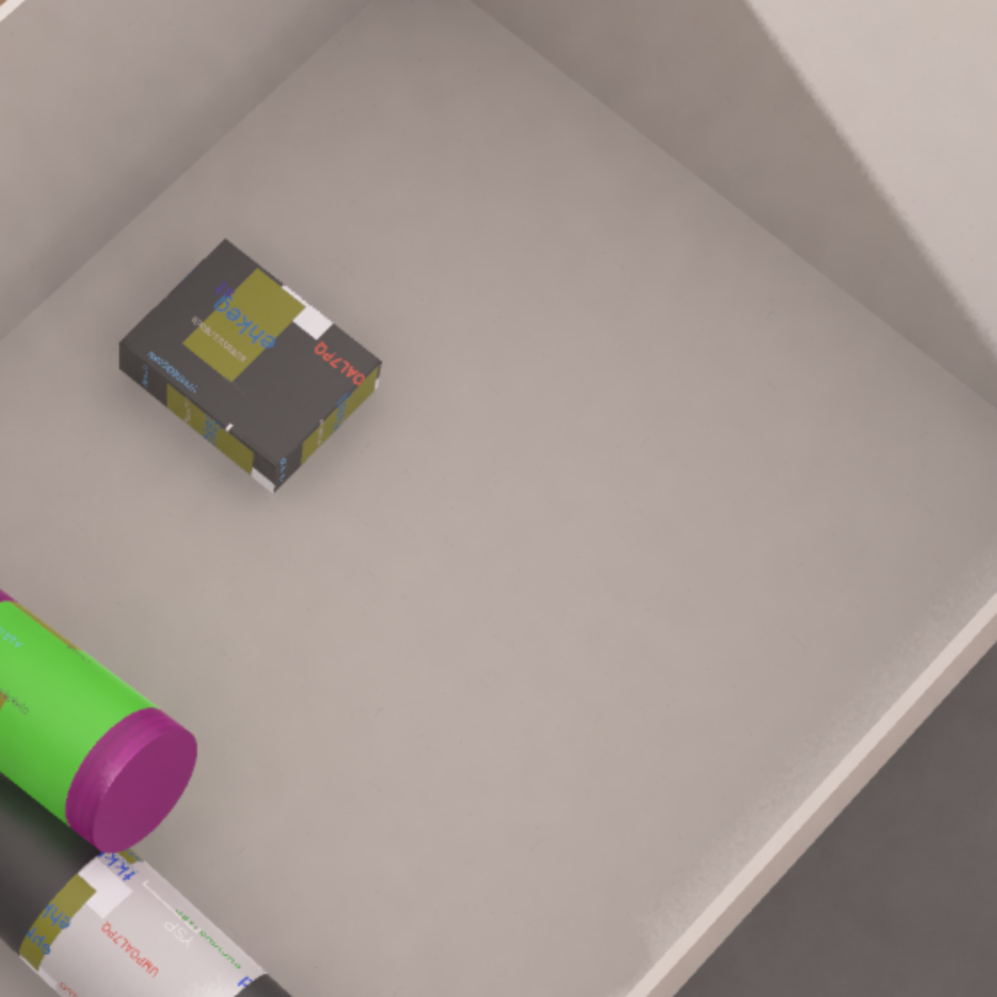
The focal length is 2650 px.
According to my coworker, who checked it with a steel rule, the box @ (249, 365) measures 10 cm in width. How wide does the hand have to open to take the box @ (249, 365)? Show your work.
Actual size ≈ 10.0 cm (from the question)
There's nothing to calculate: the width is 10.0 cm.
